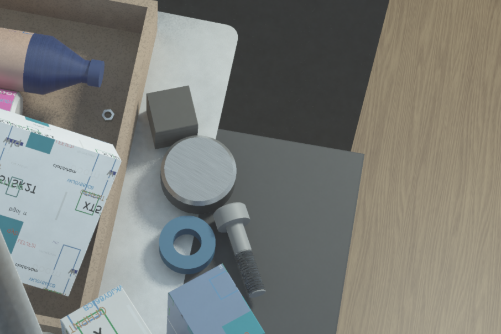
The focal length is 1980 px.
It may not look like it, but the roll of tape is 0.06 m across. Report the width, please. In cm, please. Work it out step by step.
Actual size = 6.0 cm (as stated)
Answer: 6.0 cm
